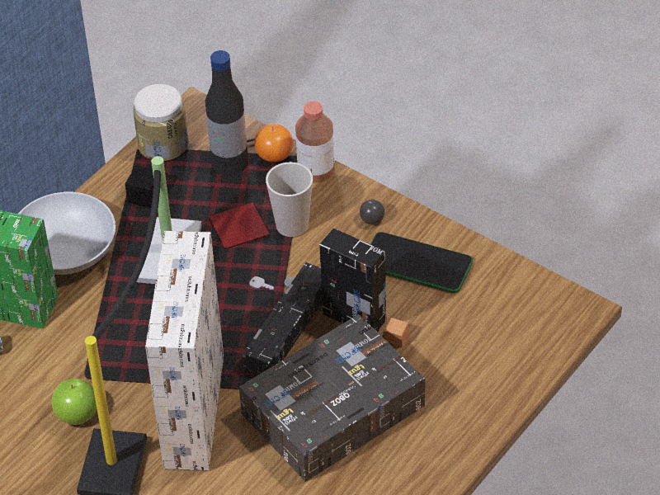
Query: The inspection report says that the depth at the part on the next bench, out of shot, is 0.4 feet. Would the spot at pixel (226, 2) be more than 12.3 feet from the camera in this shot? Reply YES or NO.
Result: YES.
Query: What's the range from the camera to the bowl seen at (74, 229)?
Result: Approx. 11.3 feet.
